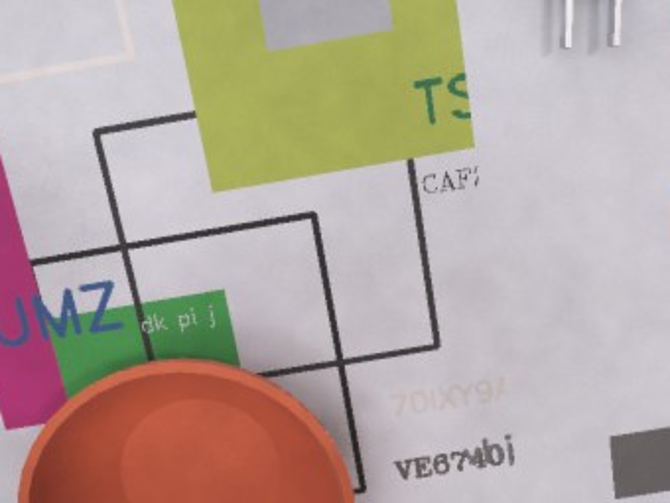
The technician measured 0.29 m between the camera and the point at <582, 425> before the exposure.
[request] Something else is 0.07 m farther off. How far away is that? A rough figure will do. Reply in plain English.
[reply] That comes to 0.36 m.
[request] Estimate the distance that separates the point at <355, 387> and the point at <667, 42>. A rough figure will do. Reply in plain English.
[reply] Straight line: 0.13 m.
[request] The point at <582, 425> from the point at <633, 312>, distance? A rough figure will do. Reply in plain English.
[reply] 0.04 m
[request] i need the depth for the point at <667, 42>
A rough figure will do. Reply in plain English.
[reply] The depth is 0.26 m.
